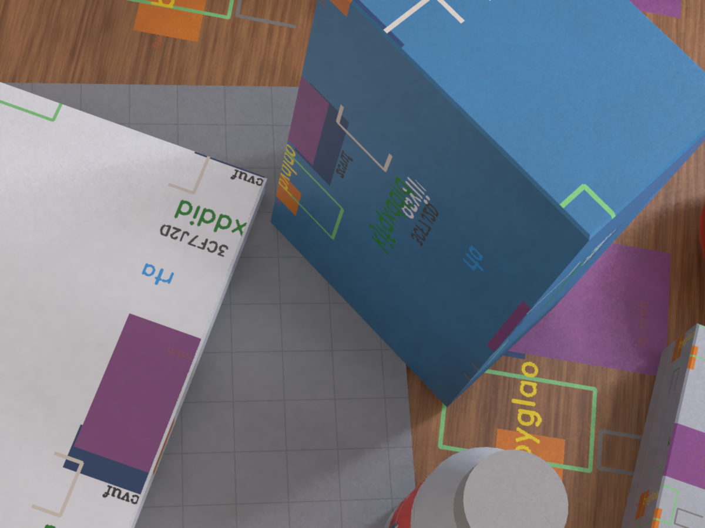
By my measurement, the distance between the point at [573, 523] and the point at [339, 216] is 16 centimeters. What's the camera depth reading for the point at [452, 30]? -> The range from the camera to the point at [452, 30] is 37 centimeters.
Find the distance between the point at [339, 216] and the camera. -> The point at [339, 216] sits 48 centimeters from the camera.
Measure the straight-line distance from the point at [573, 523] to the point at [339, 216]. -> Going straight from the point at [573, 523] to the point at [339, 216] covers 16 centimeters.
